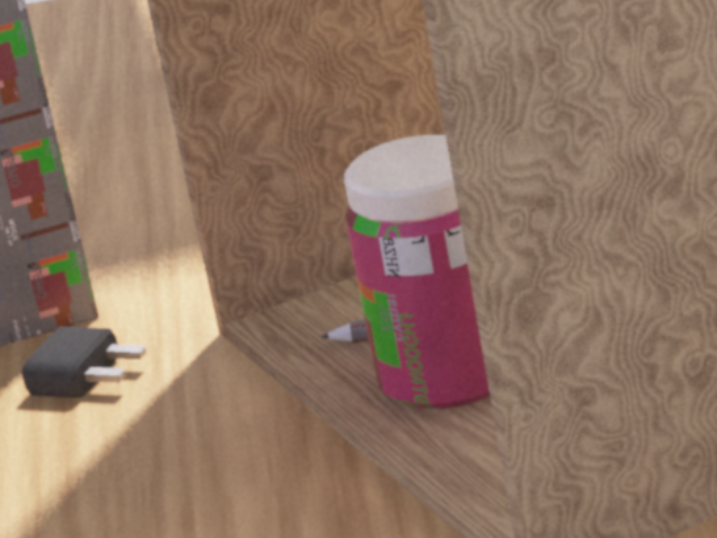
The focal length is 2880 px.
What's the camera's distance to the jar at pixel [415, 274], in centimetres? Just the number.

121.2

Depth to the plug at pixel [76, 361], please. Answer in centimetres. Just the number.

132.5

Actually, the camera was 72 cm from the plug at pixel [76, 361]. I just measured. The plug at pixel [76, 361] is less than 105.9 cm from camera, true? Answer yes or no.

yes

